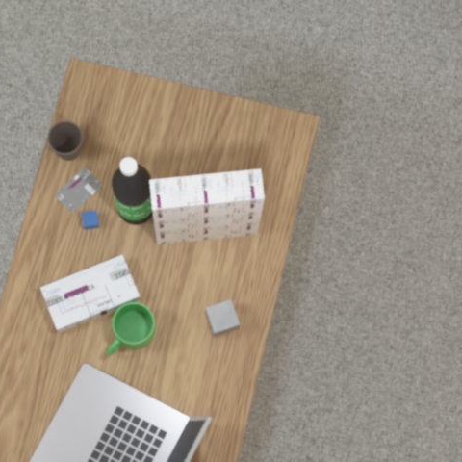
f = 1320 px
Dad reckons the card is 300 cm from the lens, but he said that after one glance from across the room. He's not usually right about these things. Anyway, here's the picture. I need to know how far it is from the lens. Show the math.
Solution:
Physical size ≈ 8.2 cm
Endpoints: (63, 203), (93, 176)
Size in the image = √((93 - 63)² + (203 - 176)²) = 40 px
Distance from the camera = focal length · physical size / size in the image = 1320 · 8.2 / 40 = 270.6 cm
